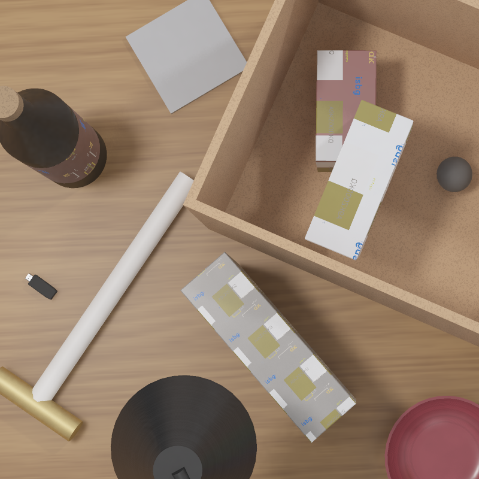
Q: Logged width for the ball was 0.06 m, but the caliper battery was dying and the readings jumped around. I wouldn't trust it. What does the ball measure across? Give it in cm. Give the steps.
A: Distance from the camera ≈ 141.6 cm
Opposite edges: (436, 174), (472, 174)
Apparent size = 472 − 436 = 36 px
Focal length ≈ 1280 px
Actual size = distance from the camera × apparent size ÷ focal length = 141.6 × 36 ÷ 1280 = 4.0 cm
